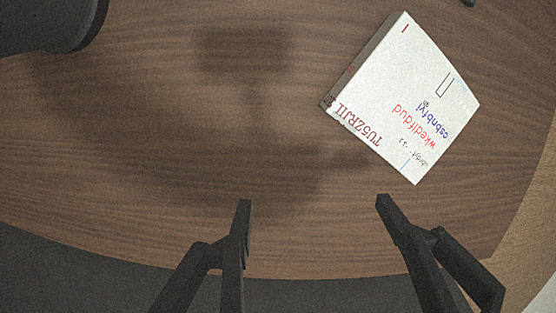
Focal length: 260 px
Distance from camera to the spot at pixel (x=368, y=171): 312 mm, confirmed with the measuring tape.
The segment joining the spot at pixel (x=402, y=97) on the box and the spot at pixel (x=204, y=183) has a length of 250 mm.
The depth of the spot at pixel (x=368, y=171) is 312 mm.
